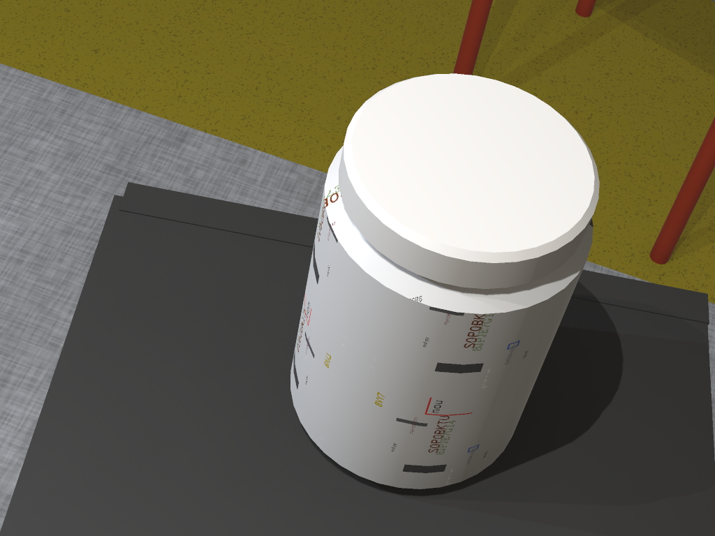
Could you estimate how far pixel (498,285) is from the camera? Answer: ~0.37 m
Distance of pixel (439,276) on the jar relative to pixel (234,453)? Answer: ~0.119 m
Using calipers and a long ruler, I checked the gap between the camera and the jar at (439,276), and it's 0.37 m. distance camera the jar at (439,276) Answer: 0.37 m
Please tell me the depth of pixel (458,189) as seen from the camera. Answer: ~0.377 m
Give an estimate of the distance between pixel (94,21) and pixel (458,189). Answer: ~1.83 m
